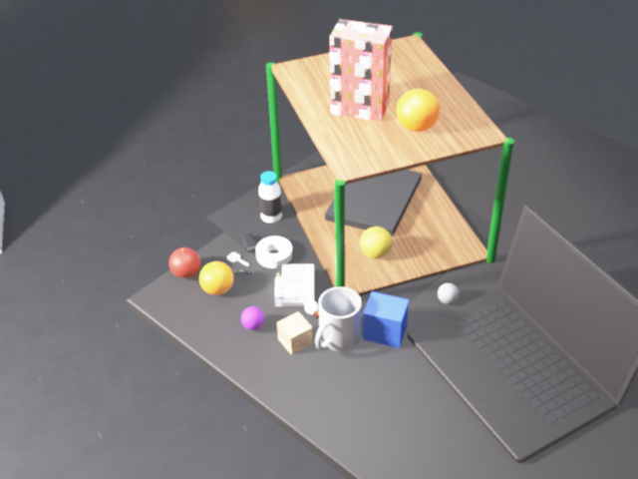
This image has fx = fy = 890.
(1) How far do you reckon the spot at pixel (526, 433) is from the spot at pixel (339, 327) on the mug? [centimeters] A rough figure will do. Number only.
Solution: 36
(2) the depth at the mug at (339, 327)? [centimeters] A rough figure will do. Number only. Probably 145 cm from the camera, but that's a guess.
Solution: 157
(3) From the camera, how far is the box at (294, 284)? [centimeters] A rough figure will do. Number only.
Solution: 170
